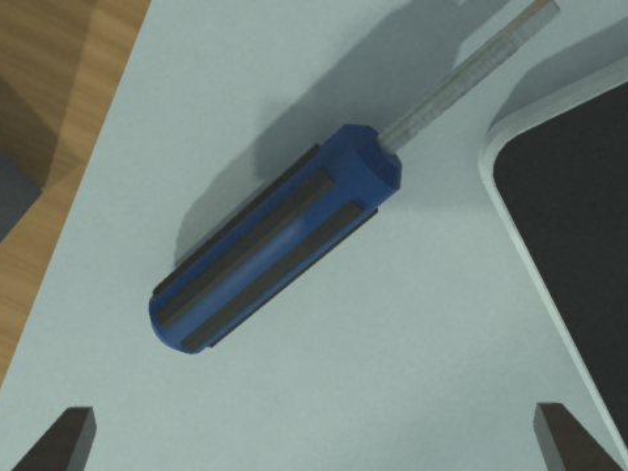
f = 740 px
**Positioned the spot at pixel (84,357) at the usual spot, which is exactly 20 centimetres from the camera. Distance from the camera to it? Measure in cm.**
20

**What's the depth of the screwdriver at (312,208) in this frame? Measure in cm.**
15.5

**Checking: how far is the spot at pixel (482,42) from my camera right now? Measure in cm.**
15.5

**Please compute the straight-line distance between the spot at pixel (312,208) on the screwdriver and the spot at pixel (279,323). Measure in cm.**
4.8

